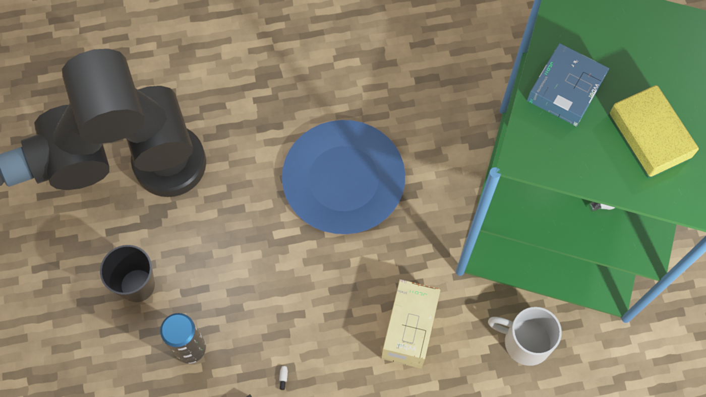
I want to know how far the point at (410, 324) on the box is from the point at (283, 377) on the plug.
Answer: 23 cm
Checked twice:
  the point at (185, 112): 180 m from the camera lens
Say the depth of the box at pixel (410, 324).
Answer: 159 cm
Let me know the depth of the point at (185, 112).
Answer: About 180 cm, going by the photo. Is 180 m a typo?
